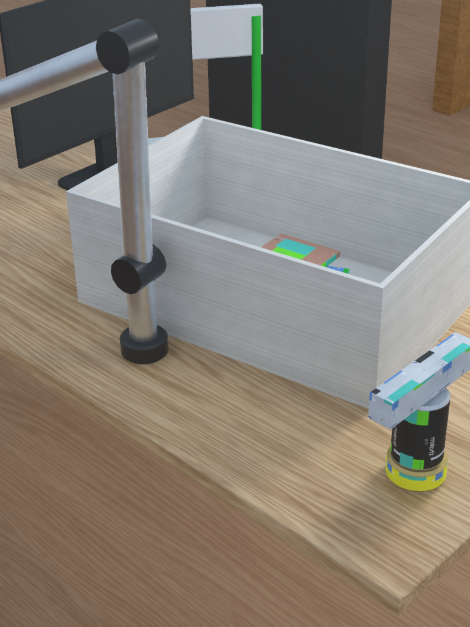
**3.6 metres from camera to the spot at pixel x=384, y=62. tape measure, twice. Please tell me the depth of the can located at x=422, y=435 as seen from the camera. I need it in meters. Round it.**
1.4 metres.

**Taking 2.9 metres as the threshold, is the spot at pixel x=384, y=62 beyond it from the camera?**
Yes.

